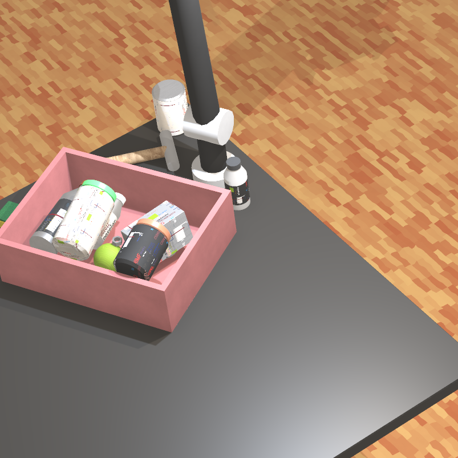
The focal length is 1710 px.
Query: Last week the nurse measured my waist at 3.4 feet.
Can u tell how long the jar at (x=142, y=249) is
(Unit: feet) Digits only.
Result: 0.4
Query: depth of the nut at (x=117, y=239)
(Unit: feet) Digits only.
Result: 11.5
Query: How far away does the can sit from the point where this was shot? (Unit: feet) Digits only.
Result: 12.4
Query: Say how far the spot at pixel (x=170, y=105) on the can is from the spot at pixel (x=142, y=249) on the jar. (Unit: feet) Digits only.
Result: 1.7
